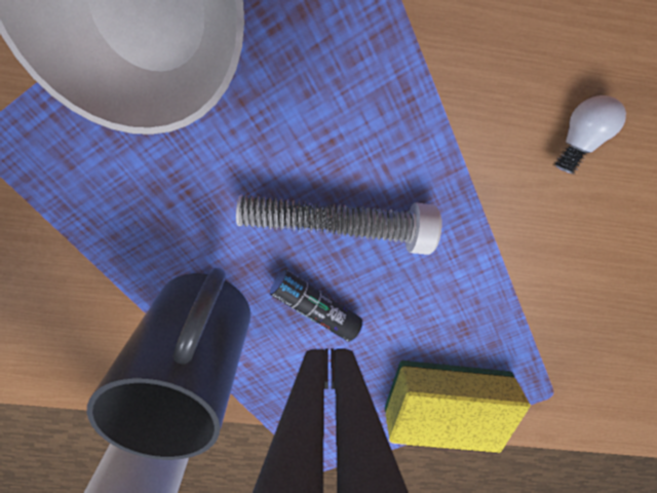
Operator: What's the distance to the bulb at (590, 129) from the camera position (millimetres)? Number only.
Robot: 192
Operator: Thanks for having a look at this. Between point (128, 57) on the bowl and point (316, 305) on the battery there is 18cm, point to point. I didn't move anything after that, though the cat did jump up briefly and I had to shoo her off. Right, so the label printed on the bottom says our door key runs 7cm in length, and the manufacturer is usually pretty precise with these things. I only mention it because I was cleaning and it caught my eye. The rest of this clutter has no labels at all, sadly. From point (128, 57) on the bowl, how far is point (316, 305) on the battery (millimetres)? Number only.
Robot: 180
